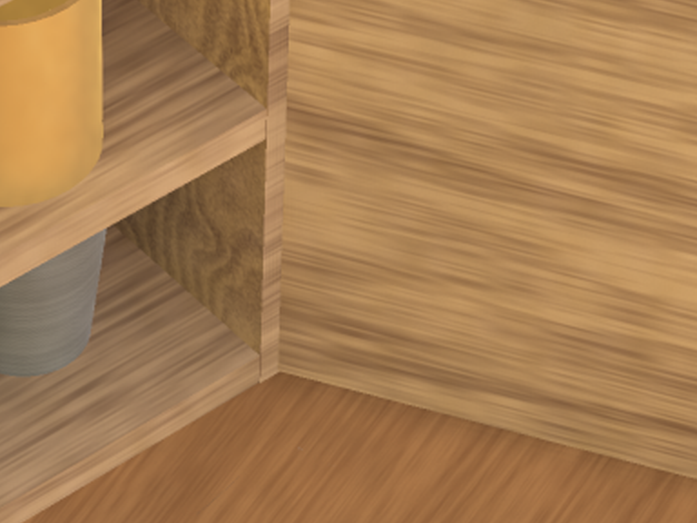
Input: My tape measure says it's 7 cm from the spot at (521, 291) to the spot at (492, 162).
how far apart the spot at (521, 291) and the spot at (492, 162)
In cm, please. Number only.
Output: 7
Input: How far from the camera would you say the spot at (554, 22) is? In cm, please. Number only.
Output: 162
